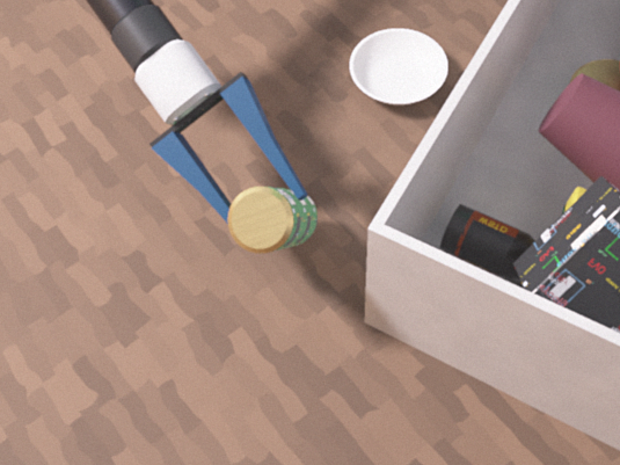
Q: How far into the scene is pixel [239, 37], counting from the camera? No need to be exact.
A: approximately 96 cm
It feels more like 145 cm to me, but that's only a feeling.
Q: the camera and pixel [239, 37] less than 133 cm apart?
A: yes
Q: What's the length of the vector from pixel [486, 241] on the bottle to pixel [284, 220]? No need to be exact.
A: approximately 20 cm
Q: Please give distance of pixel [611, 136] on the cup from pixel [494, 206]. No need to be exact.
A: approximately 15 cm
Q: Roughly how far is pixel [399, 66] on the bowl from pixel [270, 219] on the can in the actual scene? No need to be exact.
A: approximately 33 cm
